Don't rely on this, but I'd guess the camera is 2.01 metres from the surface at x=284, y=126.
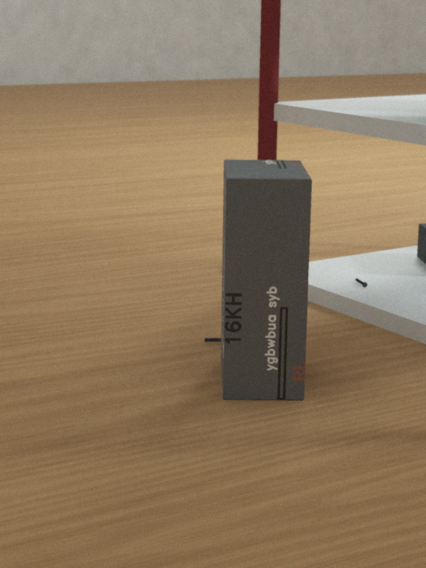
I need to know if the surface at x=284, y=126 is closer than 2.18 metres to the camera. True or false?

false

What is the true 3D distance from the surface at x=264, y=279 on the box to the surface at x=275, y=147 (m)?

0.34

